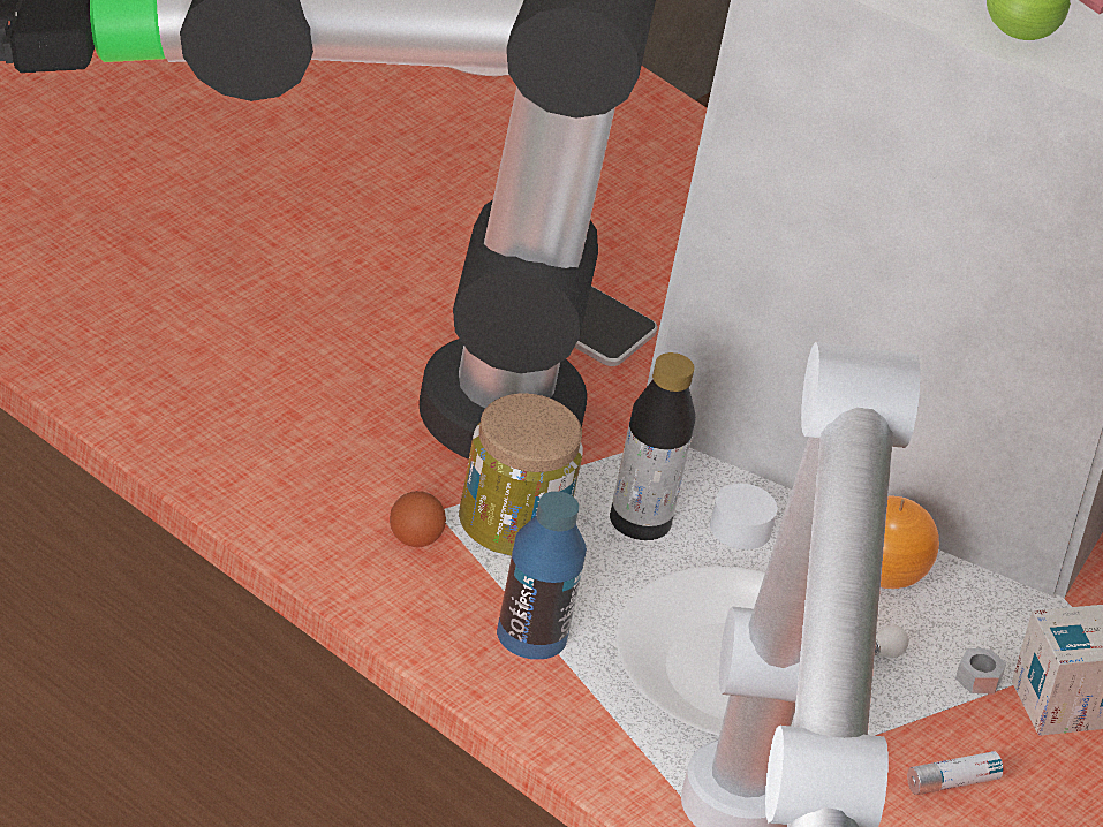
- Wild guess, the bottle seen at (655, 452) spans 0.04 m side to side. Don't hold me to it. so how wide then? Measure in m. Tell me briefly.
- Just about 0.05 m.
